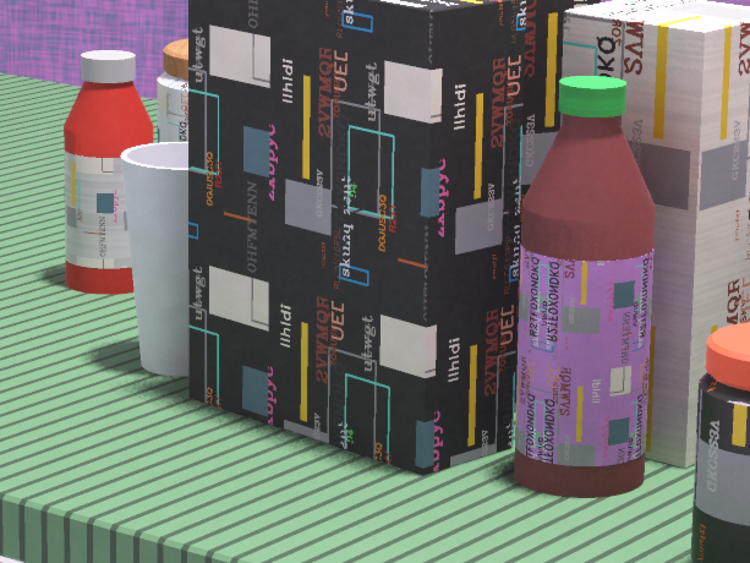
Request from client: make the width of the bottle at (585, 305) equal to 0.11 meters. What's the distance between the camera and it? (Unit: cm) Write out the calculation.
Physical size ~ 5.9 cm
Opposite edges: (520, 284), (651, 289)
Size in the image = sqrt((651 - 520)**2 + (289 - 284)**2) = 131 px
Focal length ~ 2900 px
Distance = focal length * physical size / size in the image = 2900 * 5.9 / 131 = 130.6 cm
